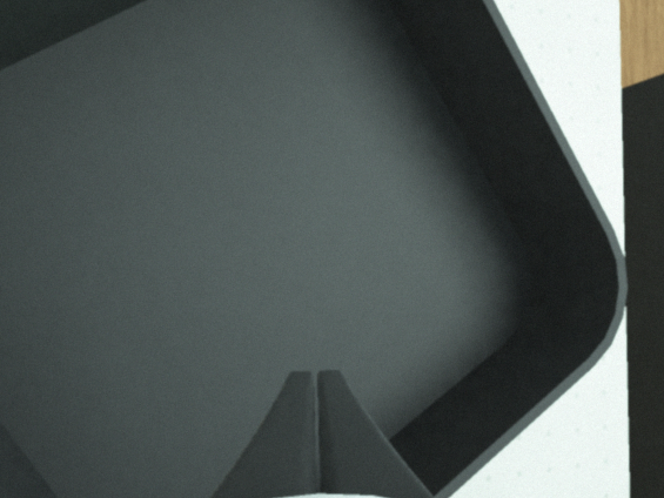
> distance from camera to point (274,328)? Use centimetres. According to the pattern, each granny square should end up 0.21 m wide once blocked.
about 31.7 cm
